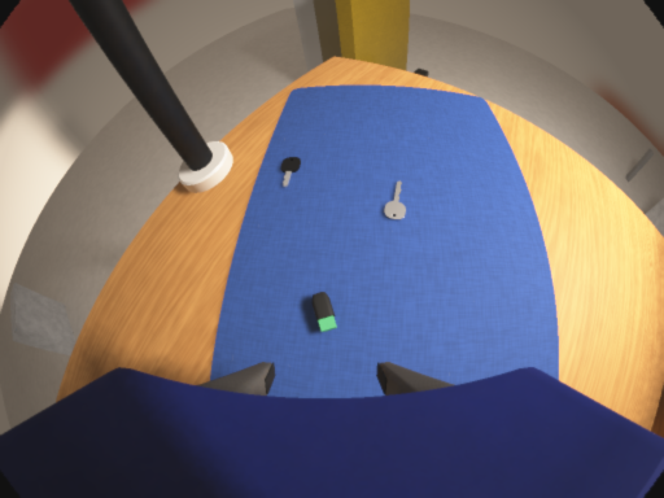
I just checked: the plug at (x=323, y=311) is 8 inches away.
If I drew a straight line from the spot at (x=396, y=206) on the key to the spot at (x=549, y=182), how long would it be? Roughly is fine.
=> 10 inches.
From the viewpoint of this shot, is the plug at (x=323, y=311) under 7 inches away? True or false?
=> False.
